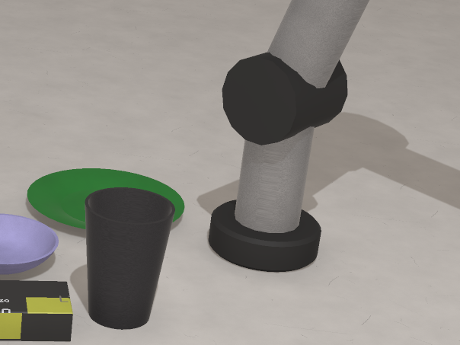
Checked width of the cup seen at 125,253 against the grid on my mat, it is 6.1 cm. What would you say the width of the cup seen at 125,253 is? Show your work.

Physical size ≈ 6.1 cm (given)
Answer: 6.1 cm
